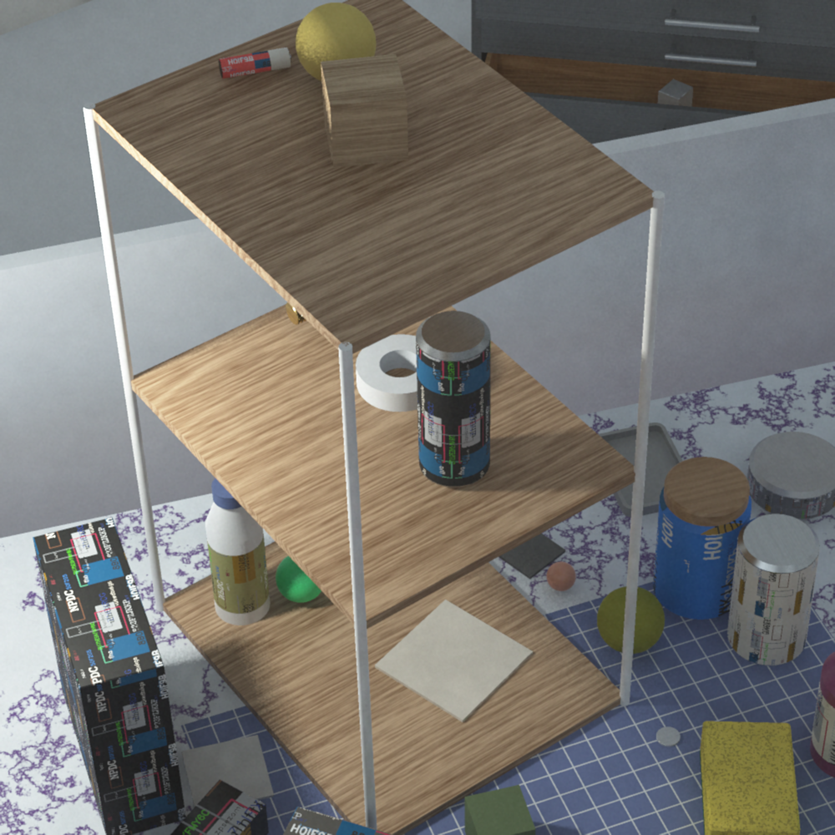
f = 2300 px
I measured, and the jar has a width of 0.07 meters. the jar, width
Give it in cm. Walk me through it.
Real size = 7.0 cm (your figure)
No estimate is needed, so the answer is 7.0 cm.
